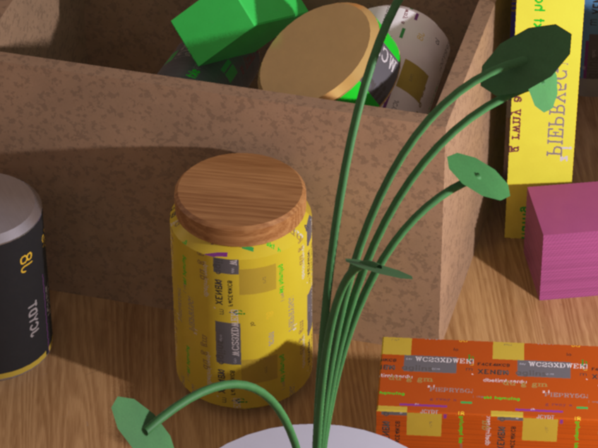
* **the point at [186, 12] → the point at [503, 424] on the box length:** 0.36 meters
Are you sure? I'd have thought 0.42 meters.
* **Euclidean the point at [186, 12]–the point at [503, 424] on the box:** 0.36 meters
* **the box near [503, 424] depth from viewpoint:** 1.44 meters
